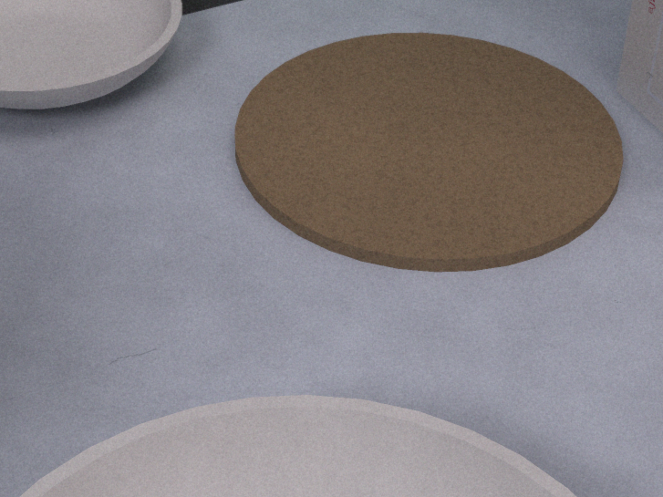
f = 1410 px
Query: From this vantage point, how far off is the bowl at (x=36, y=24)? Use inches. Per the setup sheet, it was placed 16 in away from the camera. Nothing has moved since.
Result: 16 in
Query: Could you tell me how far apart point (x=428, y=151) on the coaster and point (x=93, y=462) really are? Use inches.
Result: 6 in
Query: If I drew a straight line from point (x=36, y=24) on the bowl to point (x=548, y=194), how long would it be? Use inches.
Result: 6 in
